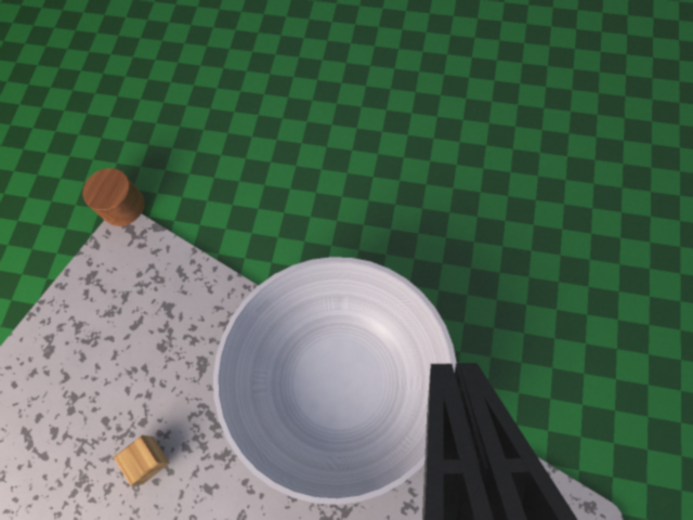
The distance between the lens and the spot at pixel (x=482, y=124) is 17.5 inches.
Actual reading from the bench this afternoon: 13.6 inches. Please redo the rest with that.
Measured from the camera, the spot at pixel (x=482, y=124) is 13.6 inches away.
